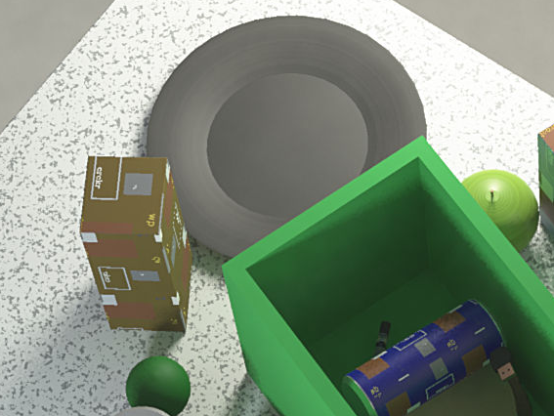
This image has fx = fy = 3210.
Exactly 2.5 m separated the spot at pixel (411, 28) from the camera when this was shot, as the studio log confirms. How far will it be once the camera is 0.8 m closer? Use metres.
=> It works out to 1.7 m.
